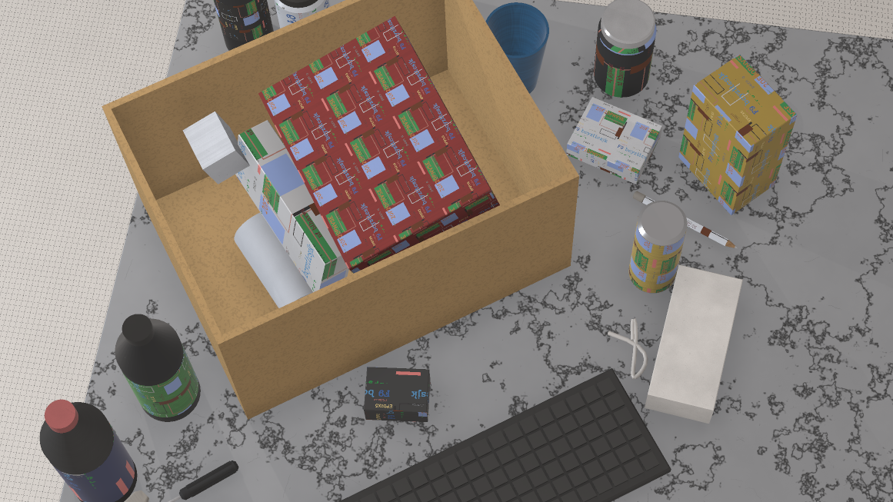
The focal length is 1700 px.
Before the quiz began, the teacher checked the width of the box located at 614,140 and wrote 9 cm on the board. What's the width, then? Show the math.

Actual size ≈ 9.0 cm (your figure)
So the width is 9.0 cm.
